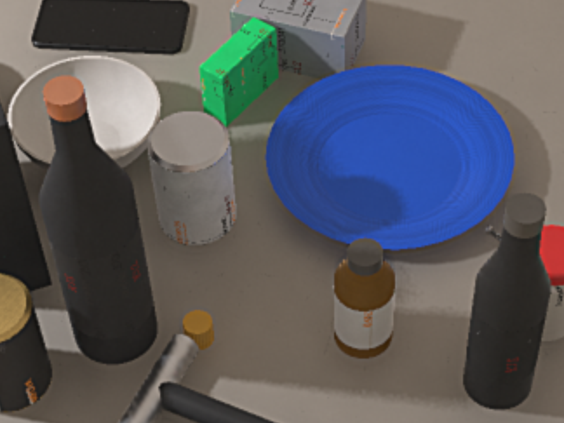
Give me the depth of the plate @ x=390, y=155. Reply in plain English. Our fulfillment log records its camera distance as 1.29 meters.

The camera is 1.29 meters from the plate @ x=390, y=155.

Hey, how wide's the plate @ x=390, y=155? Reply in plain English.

0.22 meters wide.

